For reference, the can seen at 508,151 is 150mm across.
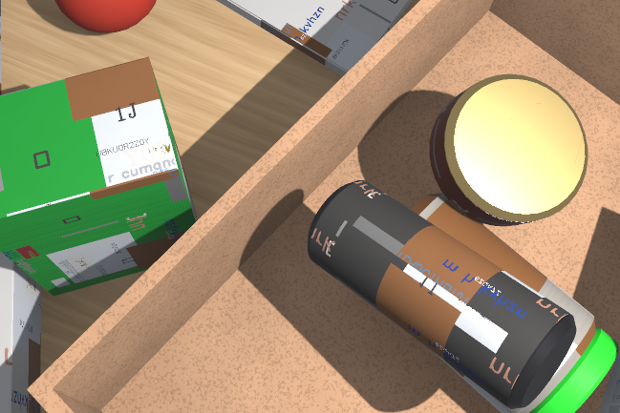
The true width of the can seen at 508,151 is 150mm.
